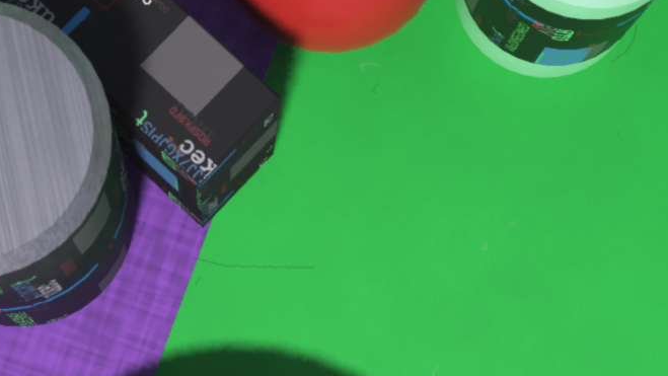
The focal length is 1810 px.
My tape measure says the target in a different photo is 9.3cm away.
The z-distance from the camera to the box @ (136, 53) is 46.2cm.
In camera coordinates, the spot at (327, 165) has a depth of 54.1cm.
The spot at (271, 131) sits 49.5cm from the camera.
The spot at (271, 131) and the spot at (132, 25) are 5.3cm apart.
